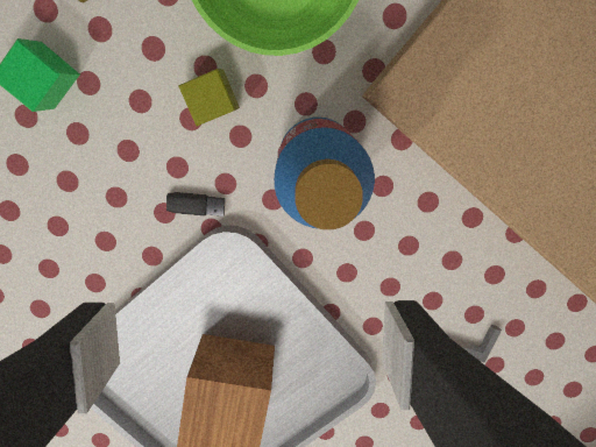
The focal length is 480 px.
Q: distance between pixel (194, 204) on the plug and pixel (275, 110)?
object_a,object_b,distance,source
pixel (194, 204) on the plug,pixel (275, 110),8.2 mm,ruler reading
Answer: I think there's been a mix-up: it looks like 8.2 centimetres, not 8.2 mm.
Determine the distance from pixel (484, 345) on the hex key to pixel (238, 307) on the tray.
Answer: Around 18.6 centimetres
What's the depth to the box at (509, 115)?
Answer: Around 28.5 centimetres
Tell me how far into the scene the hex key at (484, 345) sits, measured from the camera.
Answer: Around 35.5 centimetres
